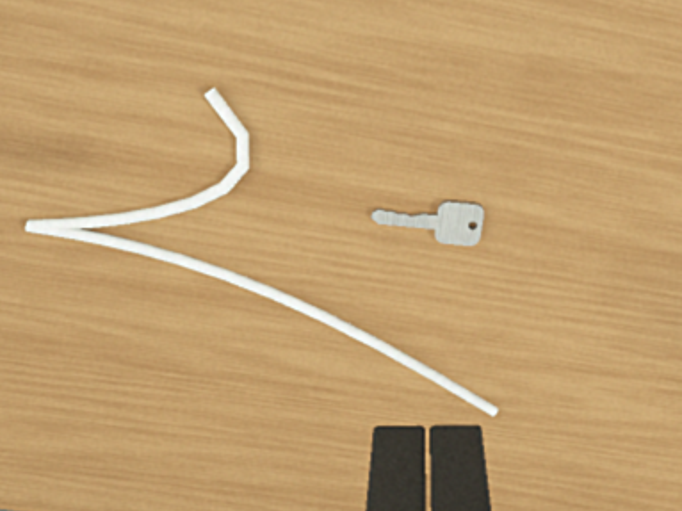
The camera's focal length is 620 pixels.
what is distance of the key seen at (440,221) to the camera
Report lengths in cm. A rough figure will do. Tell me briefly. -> Close to 25 centimetres.
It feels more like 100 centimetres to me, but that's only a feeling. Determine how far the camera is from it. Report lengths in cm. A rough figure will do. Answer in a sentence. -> The depth is 25 centimetres.
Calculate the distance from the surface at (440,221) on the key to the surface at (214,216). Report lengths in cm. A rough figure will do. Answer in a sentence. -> I get 9 centimetres.
